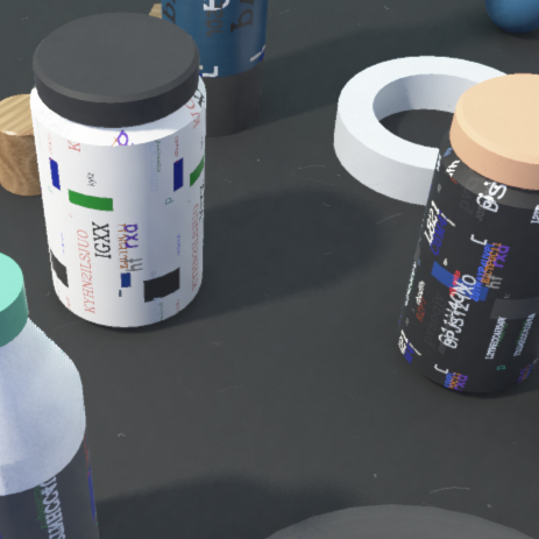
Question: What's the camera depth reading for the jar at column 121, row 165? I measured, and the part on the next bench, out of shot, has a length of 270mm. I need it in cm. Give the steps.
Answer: Physical size ≈ 14.1 cm
Opposite edges: (118, 13), (118, 326)
Size in the image = 326 - 13 = 313 px
Focal length ≈ 1000 px
Depth = focal length × physical size / size in the image = 1000 × 14.1 / 313 = 45.0 cm
